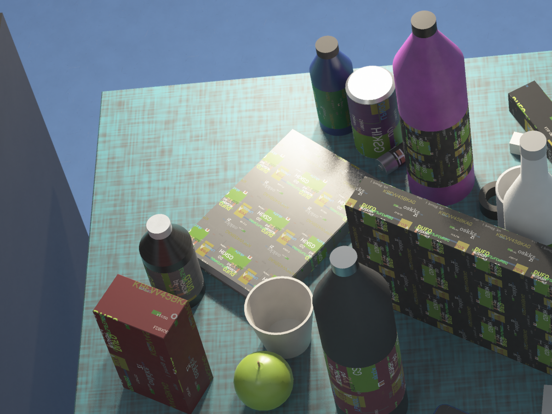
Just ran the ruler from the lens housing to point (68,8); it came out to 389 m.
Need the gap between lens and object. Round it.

I think there's been a mix-up: it looks like 389 cm, not 389 m.

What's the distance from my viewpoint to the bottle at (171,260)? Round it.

220 cm

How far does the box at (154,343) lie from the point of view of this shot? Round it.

207 cm

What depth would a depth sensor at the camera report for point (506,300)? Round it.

207 cm

